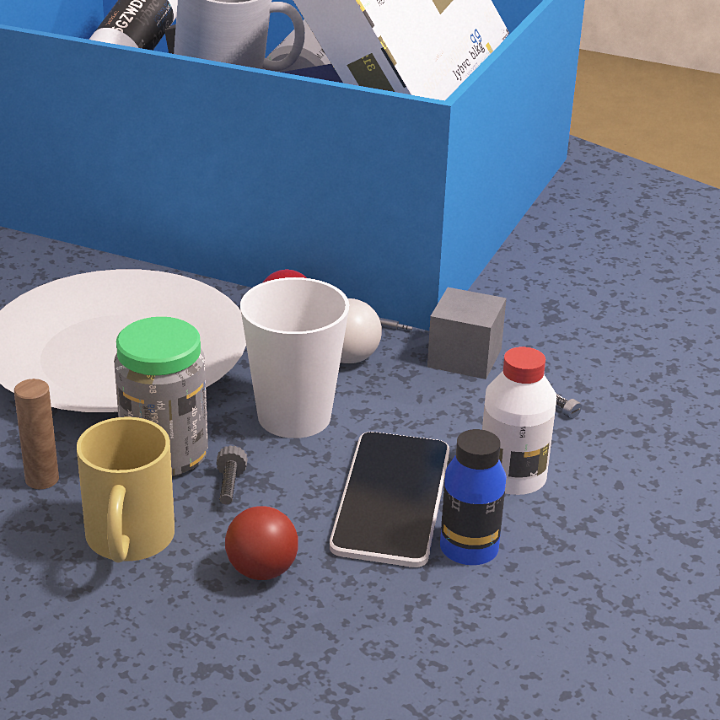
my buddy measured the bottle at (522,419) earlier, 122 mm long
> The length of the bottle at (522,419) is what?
The answer is 122 mm.
